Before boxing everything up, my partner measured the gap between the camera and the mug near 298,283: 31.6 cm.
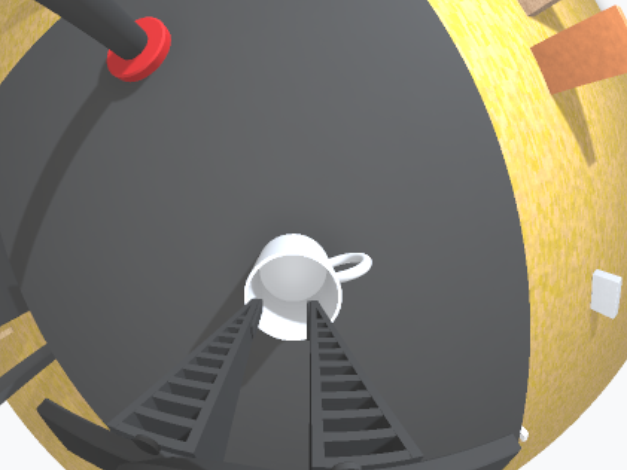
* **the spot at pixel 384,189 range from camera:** 30.9 cm
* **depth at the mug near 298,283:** 31.6 cm
